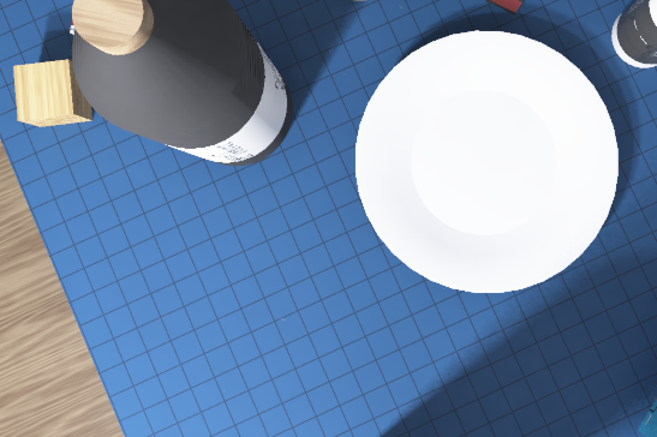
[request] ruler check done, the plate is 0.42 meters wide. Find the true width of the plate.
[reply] 0.42 meters.
